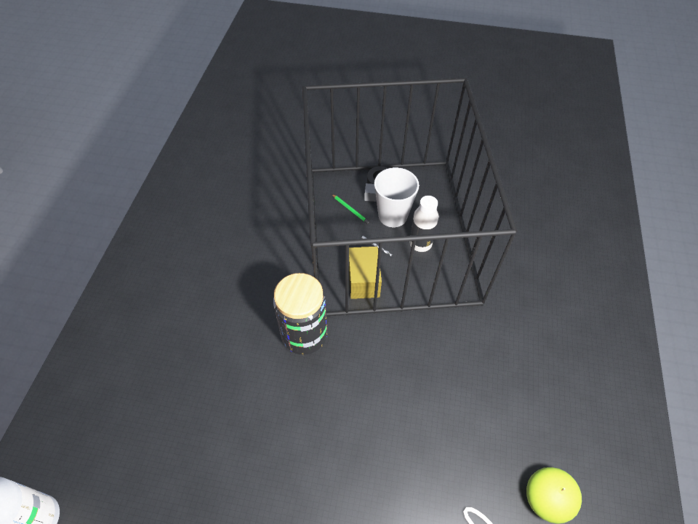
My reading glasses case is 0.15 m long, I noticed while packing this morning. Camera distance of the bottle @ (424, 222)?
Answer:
About 0.921 m.
